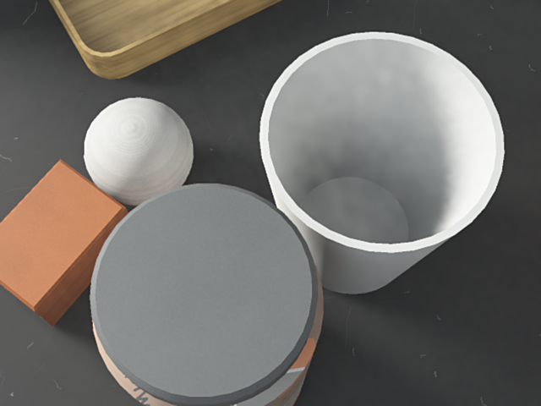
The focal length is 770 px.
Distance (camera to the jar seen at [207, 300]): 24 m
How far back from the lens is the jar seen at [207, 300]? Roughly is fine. Roughly 24 cm. The 24 m figure must have the wrong number or unit.
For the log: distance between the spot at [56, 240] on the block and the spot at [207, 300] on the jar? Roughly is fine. 14 cm
